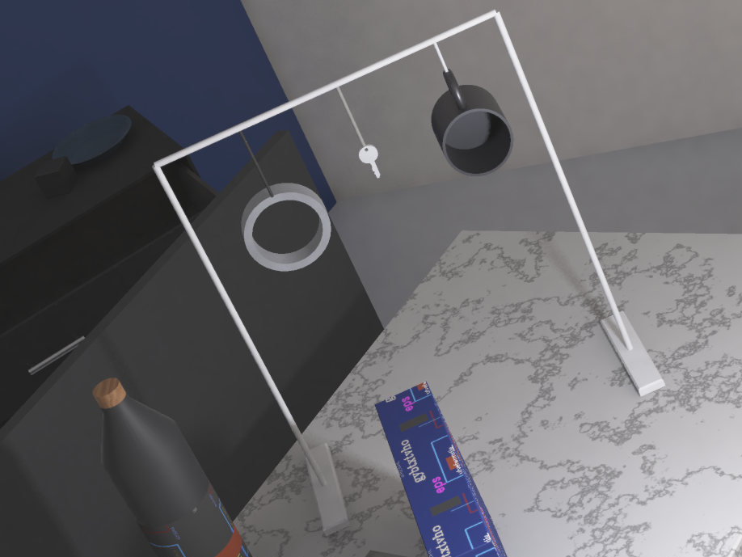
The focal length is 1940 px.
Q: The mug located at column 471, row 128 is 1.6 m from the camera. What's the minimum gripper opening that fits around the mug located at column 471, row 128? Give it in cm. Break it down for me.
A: Depth ≈ 160.0 cm, as given
Endpoints: (437, 137), (499, 106)
Span in pixels = √((499 − 437)² + (137 − 106)²) = 69 px
True span = depth × span in pixels / focal length = 160.0 × 69 / 1940 = 5.7 cm
